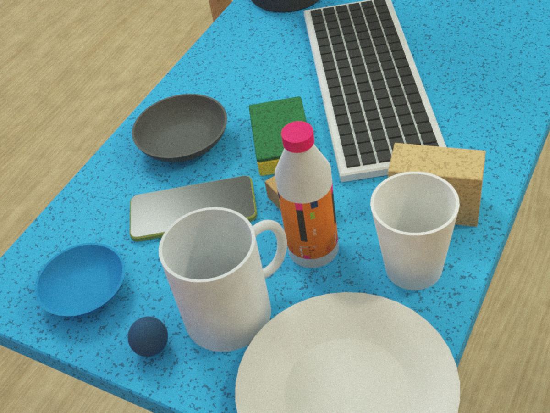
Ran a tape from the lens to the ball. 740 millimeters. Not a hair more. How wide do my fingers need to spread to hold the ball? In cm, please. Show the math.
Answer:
Depth = 74.0 cm (from the question)
Endpoints: (133, 351), (162, 322)
Size in the image = sqrt((162 - 133)^2 + (351 - 322)^2) = 41 px
Focal length ≈ 760 px
Physical size = depth * size in the image / focal length = 74.0 * 41 / 760 = 4.0 cm
